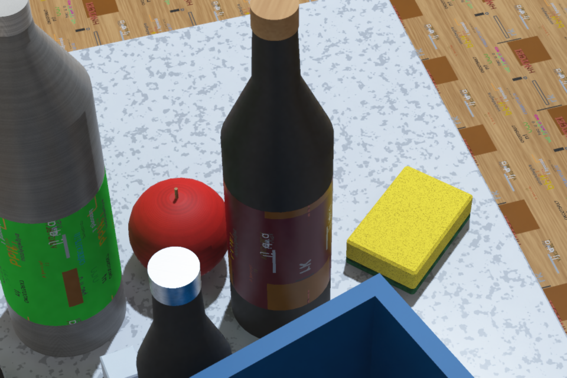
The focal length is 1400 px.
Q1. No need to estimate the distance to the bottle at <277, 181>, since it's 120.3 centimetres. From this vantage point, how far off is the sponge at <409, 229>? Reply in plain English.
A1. The camera is 143 centimetres from the sponge at <409, 229>.

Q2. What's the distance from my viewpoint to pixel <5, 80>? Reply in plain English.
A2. The camera is 112.4 centimetres from pixel <5, 80>.

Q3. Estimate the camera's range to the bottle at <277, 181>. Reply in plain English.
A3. From what you told me, 120.3 centimetres.

